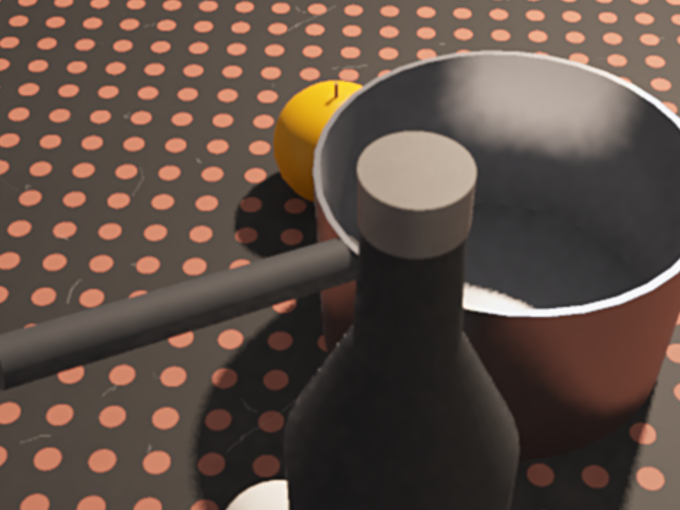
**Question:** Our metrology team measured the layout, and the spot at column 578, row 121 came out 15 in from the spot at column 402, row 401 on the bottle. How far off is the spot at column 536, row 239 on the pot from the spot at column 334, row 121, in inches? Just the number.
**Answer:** 6.7

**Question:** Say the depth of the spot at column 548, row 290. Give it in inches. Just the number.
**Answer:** 26.9

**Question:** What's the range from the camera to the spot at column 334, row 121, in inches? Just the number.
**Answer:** 24.3

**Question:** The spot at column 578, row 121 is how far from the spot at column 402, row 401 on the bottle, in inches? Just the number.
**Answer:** 15

